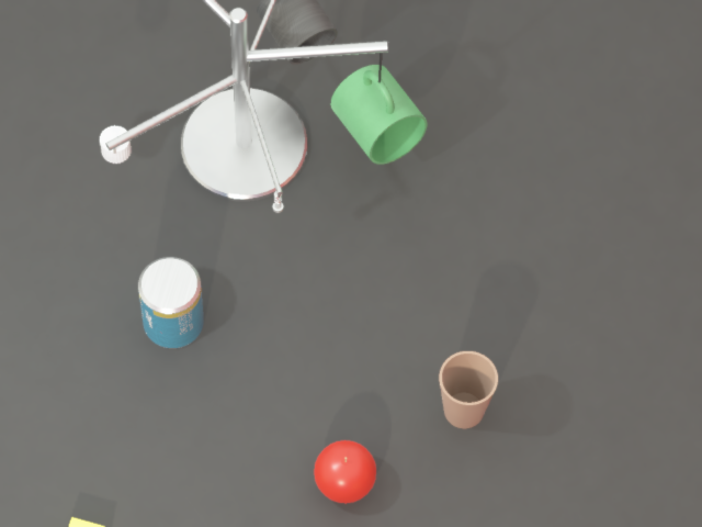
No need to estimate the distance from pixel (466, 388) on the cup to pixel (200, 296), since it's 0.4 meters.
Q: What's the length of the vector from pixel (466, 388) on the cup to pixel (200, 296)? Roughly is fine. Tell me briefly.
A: Straight line: 0.4 meters.
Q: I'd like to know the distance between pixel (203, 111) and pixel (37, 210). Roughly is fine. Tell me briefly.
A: 0.3 meters
